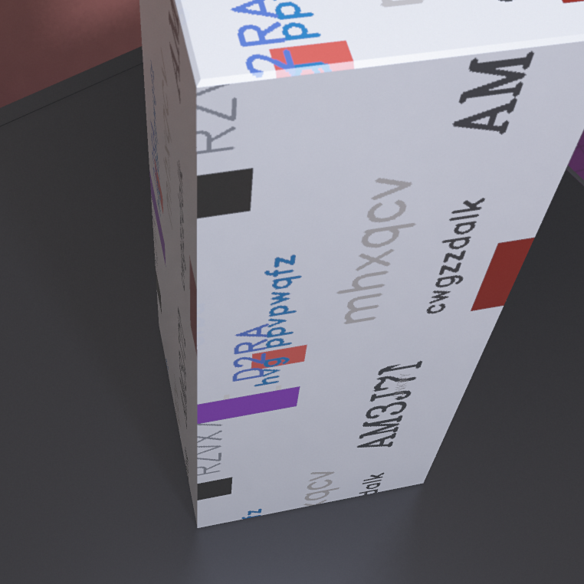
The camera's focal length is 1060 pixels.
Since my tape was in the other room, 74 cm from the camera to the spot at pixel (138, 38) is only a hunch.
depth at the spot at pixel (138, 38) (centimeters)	77
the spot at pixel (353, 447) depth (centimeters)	29
